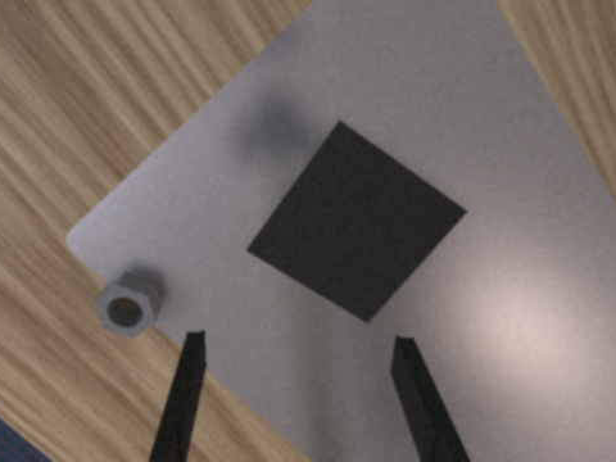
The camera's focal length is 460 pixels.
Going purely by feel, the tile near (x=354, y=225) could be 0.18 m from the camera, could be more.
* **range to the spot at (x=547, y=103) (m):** 0.249
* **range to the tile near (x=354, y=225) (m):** 0.265
